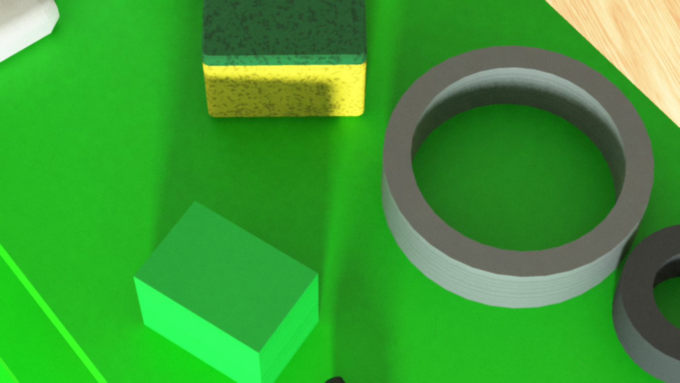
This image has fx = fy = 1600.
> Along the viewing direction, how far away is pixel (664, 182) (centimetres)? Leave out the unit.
58.6
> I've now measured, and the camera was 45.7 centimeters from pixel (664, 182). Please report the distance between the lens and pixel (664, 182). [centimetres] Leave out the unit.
45.7
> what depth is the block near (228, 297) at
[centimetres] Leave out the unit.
40.6
